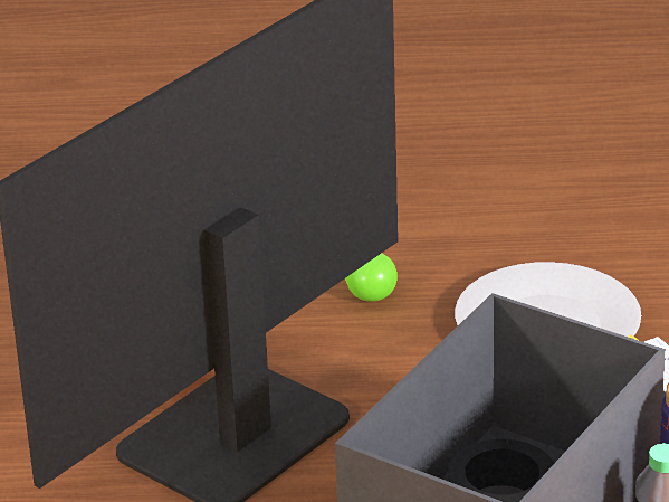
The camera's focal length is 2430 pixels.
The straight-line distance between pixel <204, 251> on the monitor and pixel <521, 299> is 0.5 m.
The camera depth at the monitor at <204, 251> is 2.47 m.
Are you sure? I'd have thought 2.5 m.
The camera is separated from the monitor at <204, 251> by 2.47 m.
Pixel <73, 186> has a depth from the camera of 2.27 m.
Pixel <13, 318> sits 2.28 m from the camera.
